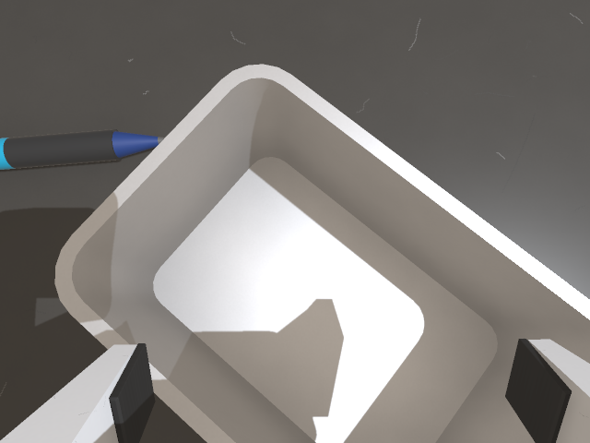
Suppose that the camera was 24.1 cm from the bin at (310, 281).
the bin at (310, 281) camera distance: 24.1 cm
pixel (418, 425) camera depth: 22.5 cm
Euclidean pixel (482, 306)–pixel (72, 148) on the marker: 25.3 cm
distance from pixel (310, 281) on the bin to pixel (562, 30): 24.8 cm
